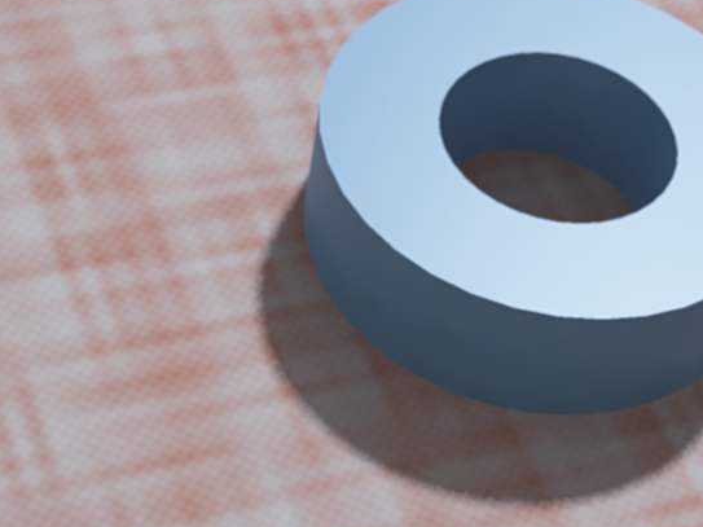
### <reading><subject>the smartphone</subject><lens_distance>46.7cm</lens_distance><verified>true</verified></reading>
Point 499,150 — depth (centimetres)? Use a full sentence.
The range from the camera to point 499,150 is 30.7cm.

